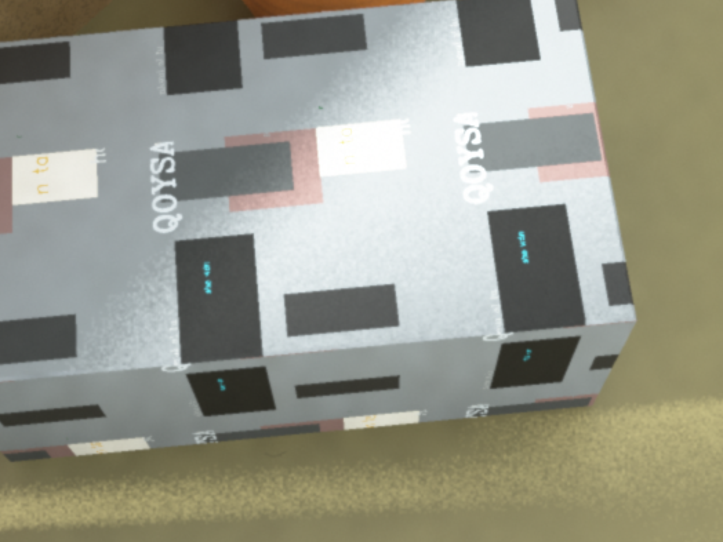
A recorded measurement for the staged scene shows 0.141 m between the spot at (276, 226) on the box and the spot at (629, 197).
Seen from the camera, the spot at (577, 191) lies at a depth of 0.349 m.
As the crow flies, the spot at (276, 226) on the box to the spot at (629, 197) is 0.141 m.
